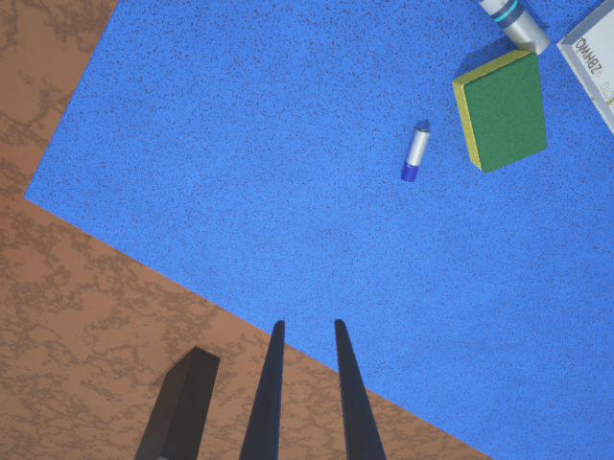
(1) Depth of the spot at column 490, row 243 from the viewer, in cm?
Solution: 39.5 centimeters
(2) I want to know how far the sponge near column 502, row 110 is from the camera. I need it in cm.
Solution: 28.3 centimeters
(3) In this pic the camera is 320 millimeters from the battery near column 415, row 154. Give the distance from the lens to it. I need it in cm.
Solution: 32 centimeters
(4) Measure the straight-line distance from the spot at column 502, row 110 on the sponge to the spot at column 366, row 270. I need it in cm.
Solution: 21.8 centimeters
